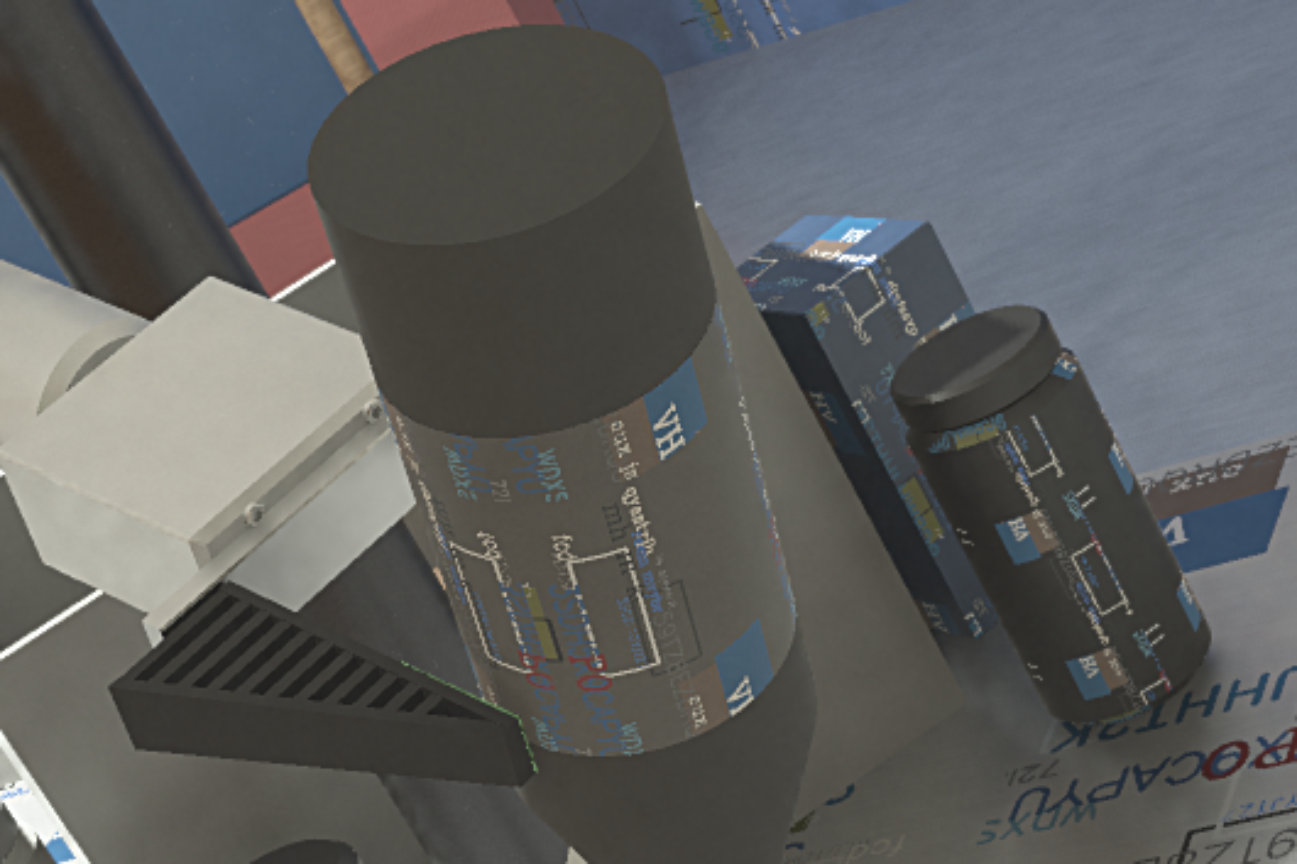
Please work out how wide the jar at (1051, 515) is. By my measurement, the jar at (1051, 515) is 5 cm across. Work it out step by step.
Physical size ~ 5.0 cm (from the question)
No estimate is needed, so the answer is 5.0 cm.
